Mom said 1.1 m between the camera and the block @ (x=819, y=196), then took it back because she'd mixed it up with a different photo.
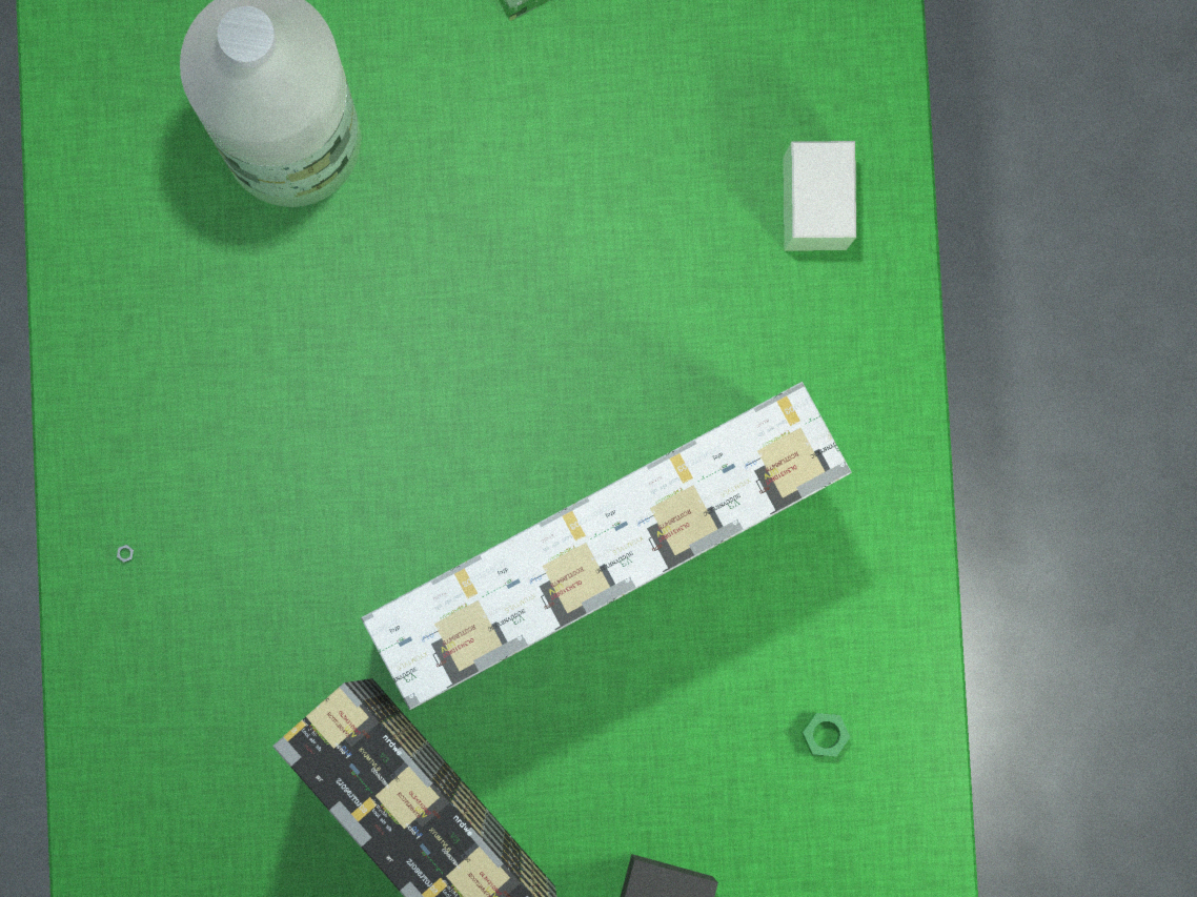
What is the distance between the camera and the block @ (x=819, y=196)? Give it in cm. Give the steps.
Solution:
Actual size ≈ 6.7 cm
Endpoints: (819, 141), (819, 249)
Size in the image = 249 - 141 = 108 px
Focal length ≈ 2910 px
Distance = focal length × actual size / size in the image = 2910 × 6.7 / 108 = 180.5 cm
